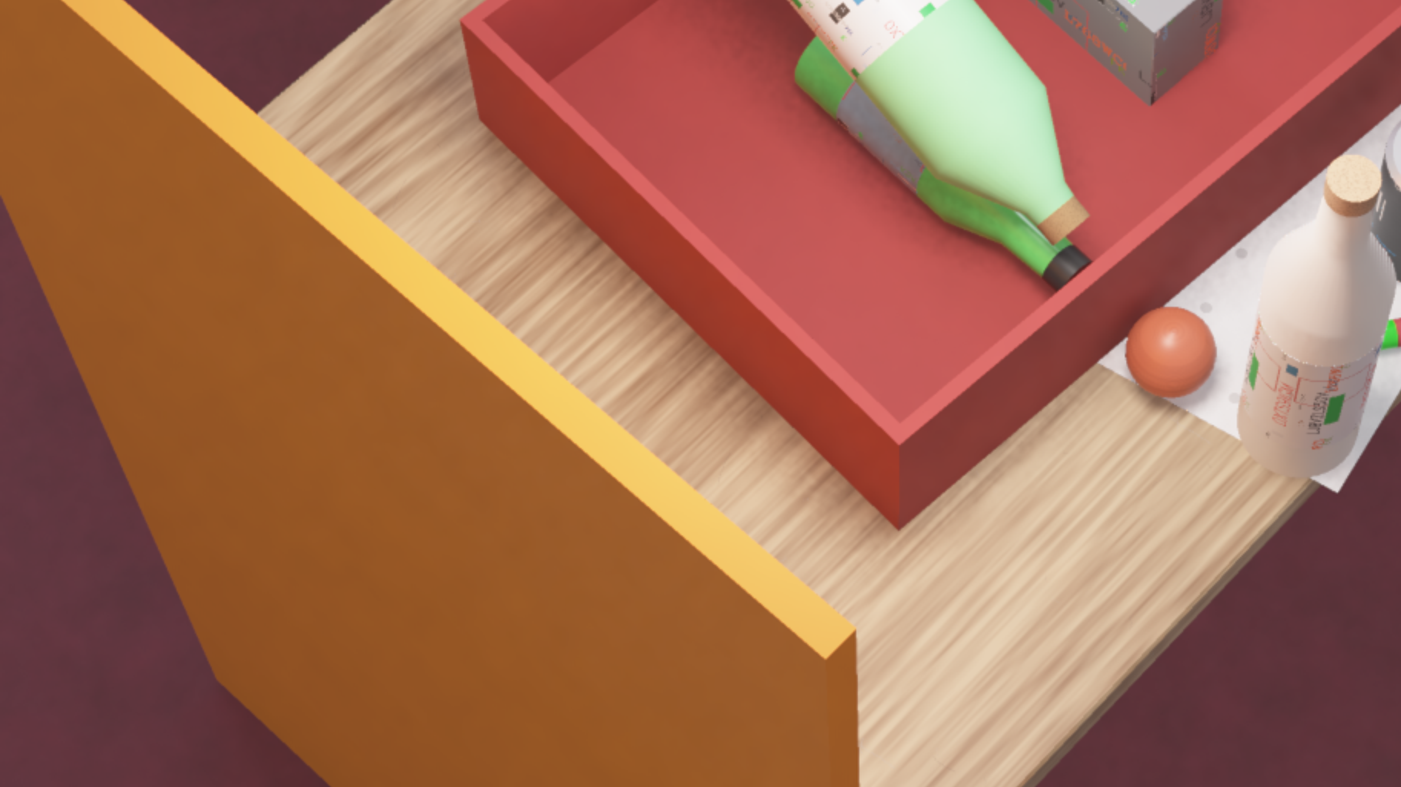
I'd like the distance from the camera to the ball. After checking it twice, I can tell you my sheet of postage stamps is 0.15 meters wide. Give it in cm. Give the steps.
Actual size ≈ 5.6 cm
Edge pixels: (1125, 352), (1216, 352)
Apparent size = 1216 − 1125 = 91 px
Focal length ≈ 3460 px
Depth = focal length × actual size ÷ apparent size = 3460 × 5.6 ÷ 91 = 212.9 cm
